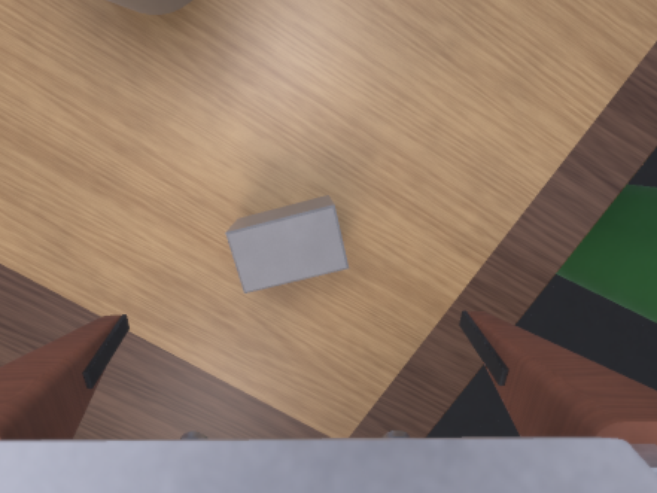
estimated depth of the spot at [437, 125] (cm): 24
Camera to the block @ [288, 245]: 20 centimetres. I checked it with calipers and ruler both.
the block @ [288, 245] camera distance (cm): 20
